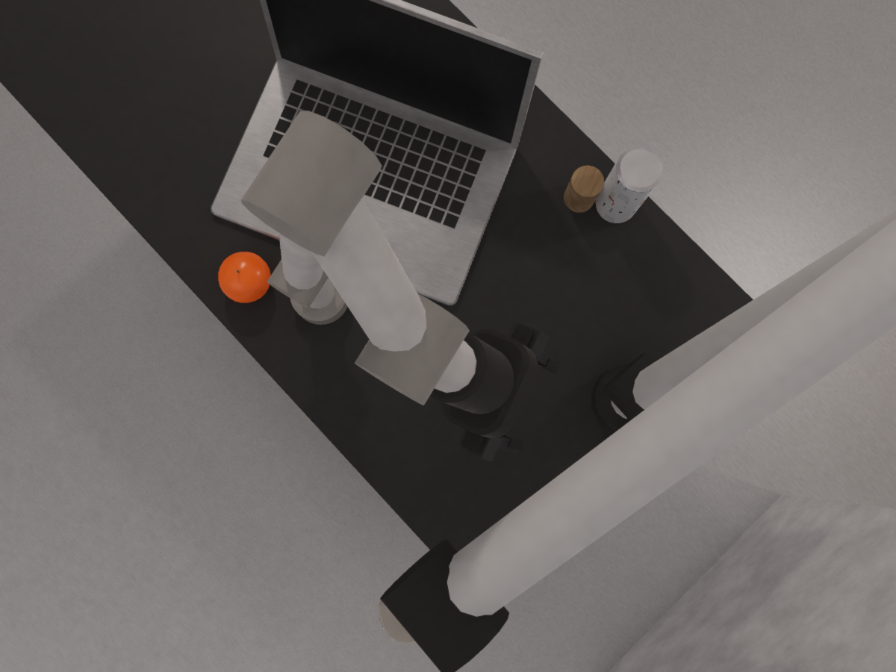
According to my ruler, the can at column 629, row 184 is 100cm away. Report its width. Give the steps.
Distance from the camera ≈ 100.0 cm (from the question)
Opposite edges: (610, 171), (645, 198)
Span in pixels = √((645 − 610)² + (198 − 171)²) = 44 px
Focal length ≈ 820 px
Actual span = distance from the camera × span in pixels ÷ focal length = 100.0 × 44 ÷ 820 = 5.4 cm
